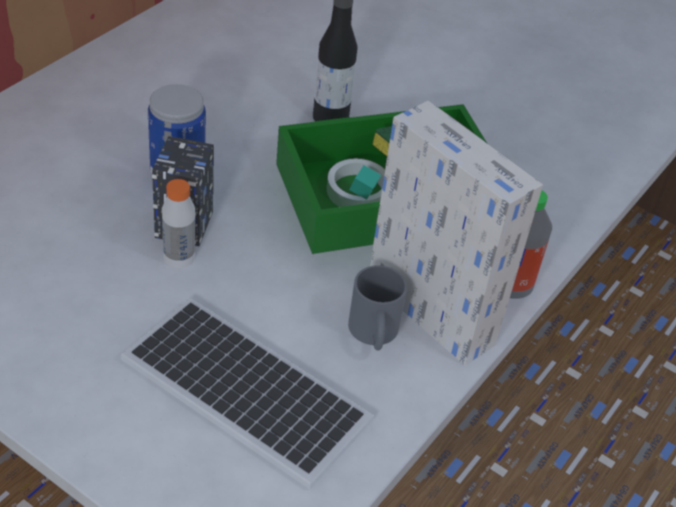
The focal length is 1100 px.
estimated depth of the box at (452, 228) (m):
1.33
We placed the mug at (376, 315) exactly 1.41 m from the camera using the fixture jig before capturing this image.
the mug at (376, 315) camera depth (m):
1.41
